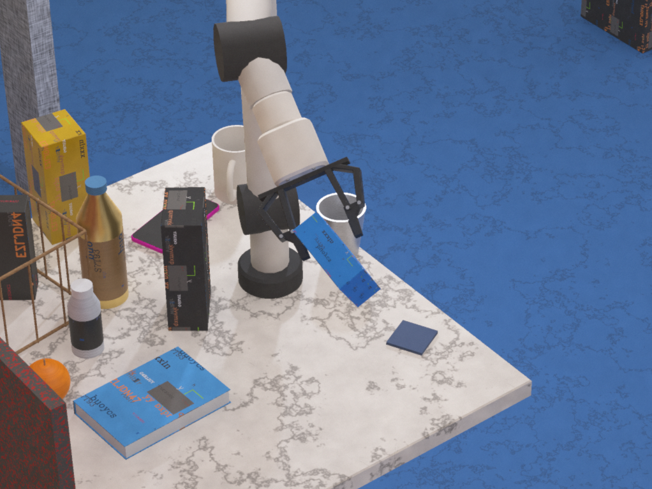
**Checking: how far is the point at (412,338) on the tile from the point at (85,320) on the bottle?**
around 0.46 metres

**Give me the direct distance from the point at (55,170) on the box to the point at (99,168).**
around 1.58 metres

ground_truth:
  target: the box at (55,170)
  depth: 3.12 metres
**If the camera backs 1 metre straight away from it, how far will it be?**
4.12 metres

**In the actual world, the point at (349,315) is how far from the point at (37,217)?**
around 0.51 metres

